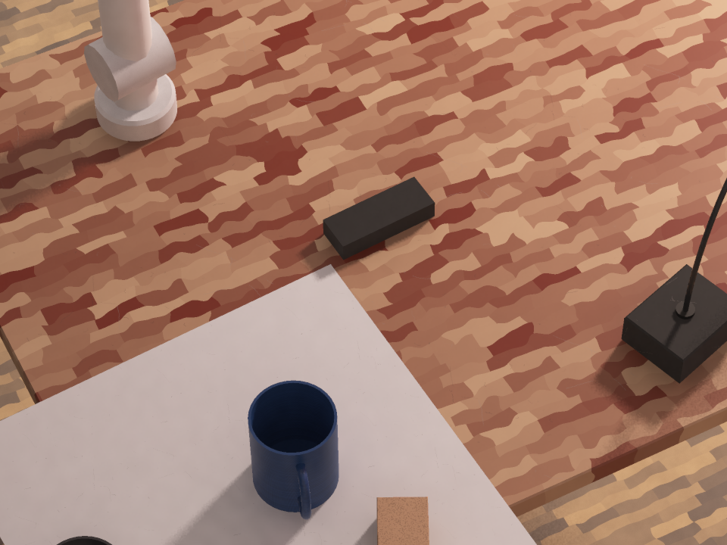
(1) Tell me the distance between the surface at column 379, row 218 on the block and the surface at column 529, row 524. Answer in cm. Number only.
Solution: 81
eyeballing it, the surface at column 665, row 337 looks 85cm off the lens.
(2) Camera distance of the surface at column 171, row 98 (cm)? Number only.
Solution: 272
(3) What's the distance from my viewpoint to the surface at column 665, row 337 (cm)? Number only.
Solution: 250
